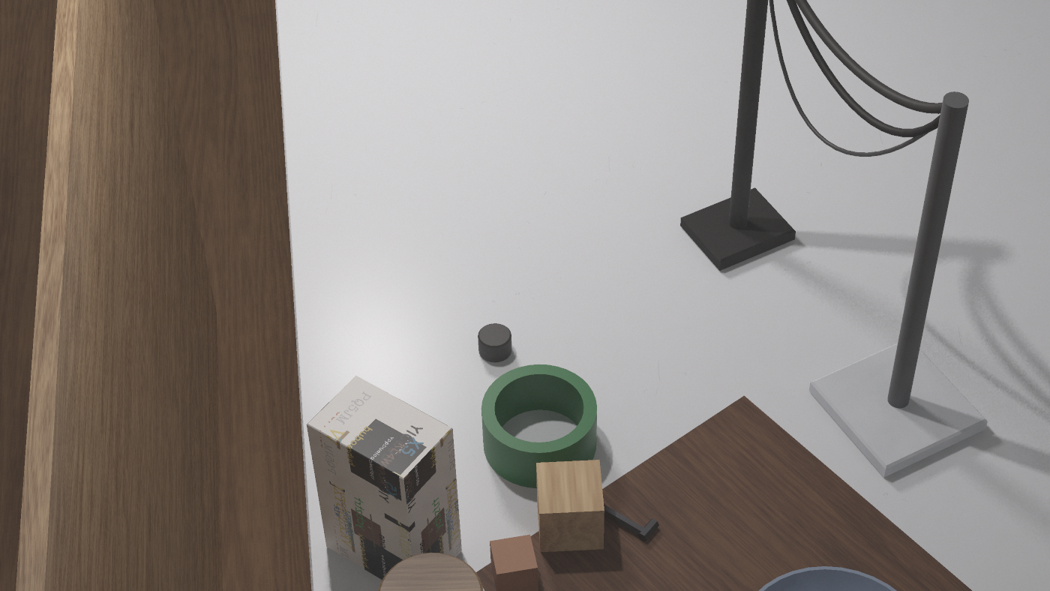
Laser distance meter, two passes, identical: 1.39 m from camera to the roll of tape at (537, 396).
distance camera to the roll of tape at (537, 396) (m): 1.39
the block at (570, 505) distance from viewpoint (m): 1.28
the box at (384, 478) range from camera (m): 1.2
